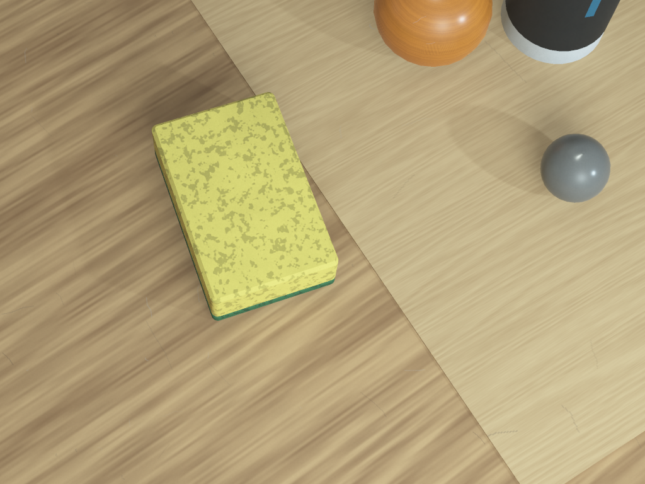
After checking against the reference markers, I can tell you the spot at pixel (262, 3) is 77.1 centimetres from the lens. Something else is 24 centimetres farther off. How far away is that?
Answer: 101.1 centimetres
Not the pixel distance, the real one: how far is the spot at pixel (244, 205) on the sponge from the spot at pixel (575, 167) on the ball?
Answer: 18.1 centimetres
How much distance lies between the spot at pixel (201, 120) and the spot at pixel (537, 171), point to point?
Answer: 19.5 centimetres
